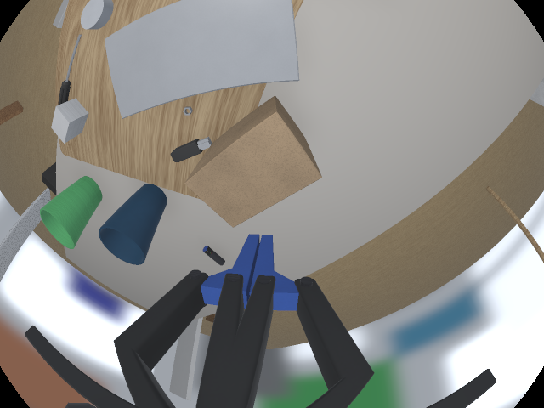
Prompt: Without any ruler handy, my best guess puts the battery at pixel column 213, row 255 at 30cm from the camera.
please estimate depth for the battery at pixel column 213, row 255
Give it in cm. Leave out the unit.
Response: 34.7

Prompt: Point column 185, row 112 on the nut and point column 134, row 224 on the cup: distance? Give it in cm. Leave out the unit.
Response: 14.6

